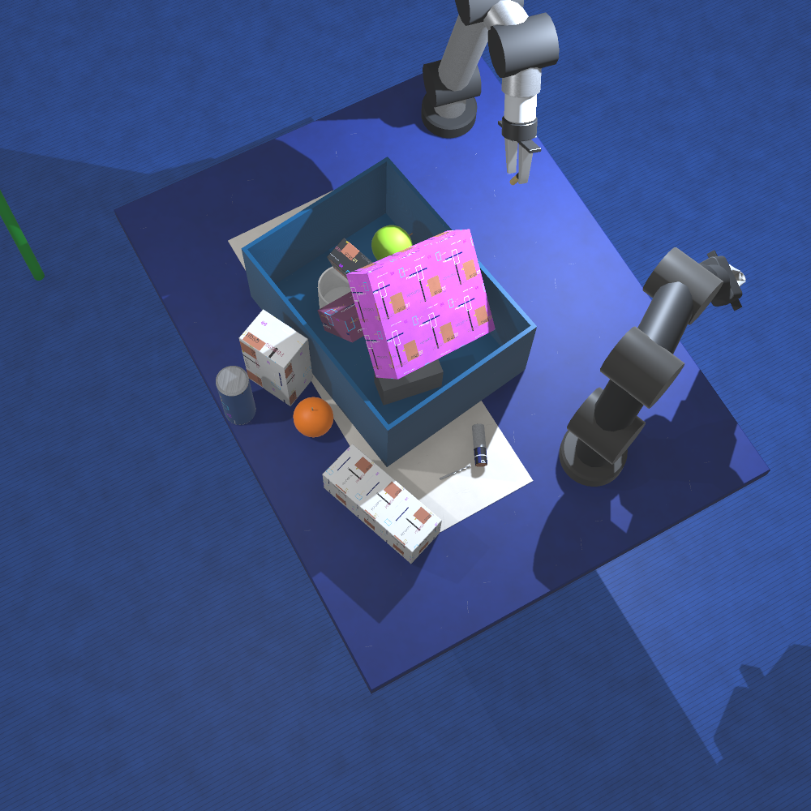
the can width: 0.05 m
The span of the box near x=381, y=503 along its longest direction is 0.2 m.
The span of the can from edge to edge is 0.05 m.
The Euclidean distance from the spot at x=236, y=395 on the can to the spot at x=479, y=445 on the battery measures 0.42 m.
